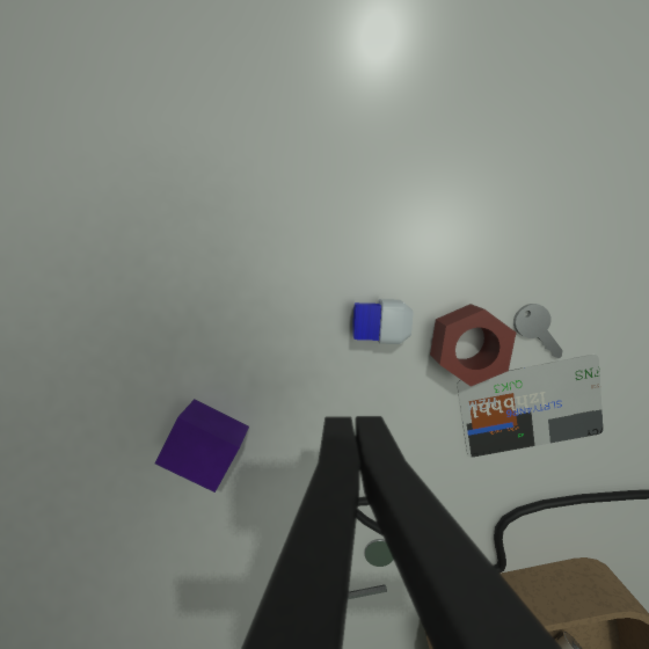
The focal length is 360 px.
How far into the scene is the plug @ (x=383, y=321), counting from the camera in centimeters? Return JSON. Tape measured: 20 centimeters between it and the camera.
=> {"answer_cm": 20}
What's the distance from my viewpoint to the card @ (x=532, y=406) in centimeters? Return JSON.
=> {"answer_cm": 22.8}
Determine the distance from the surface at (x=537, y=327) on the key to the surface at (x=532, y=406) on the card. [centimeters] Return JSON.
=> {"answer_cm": 5.2}
